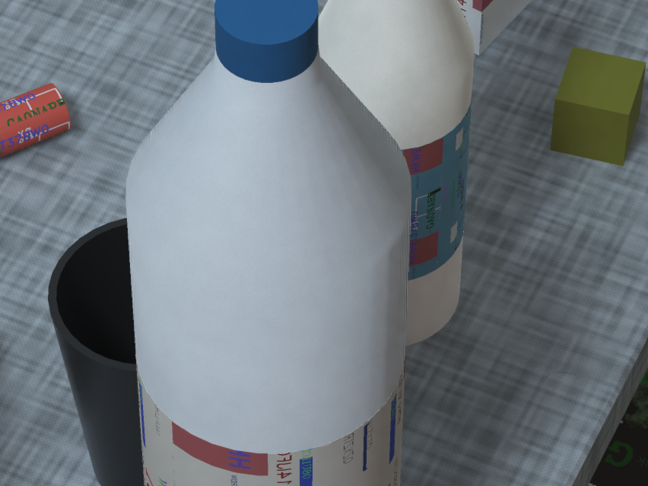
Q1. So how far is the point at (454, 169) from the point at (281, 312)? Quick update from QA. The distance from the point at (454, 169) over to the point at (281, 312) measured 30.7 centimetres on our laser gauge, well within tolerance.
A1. The segment joining the point at (454, 169) and the point at (281, 312) has a length of 30.7 centimetres.

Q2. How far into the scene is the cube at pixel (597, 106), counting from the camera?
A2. The distance from the camera to the cube at pixel (597, 106) is 166 centimetres.

